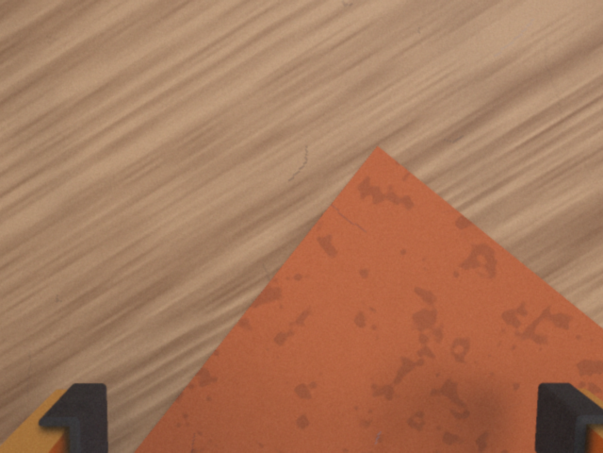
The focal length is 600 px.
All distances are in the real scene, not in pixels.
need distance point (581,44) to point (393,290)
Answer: ~8 cm
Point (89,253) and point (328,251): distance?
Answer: ~6.3 cm
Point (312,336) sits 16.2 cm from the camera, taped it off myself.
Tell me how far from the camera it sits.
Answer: 16.2 cm
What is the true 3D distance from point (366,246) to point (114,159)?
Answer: ~7 cm
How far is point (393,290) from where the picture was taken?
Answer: ~16.1 cm
